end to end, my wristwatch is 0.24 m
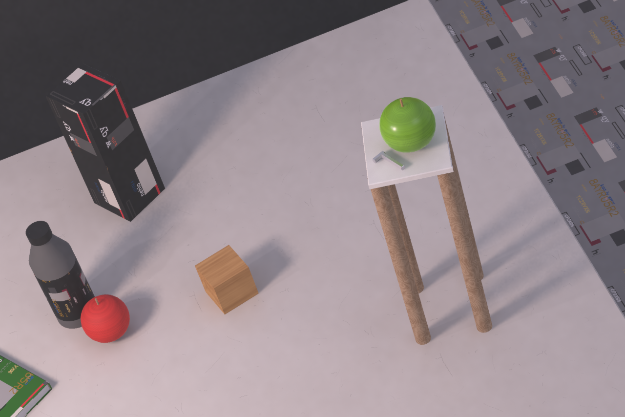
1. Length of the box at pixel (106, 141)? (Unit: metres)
0.21 m
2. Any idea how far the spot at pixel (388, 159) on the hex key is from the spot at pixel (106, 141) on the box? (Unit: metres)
0.49 m
